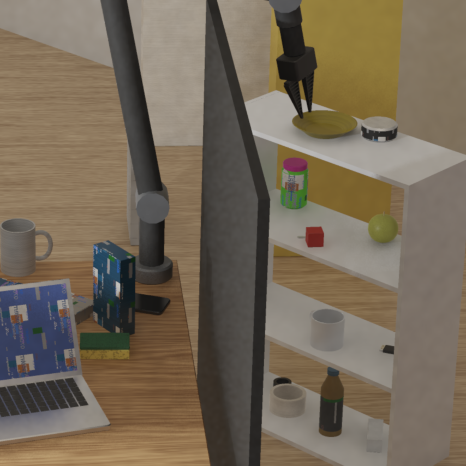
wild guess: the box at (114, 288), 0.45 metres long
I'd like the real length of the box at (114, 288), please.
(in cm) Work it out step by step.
Depth ~ 454.8 cm
Edges: (113, 332), (114, 244)
Size in pixels = sqrt((114 - 113)**2 + (332 - 244)**2) = 88 px
Focal length ~ 2280 px
Real size = depth * size in pixels / focal length = 454.8 * 88 / 2280 = 17.6 cm
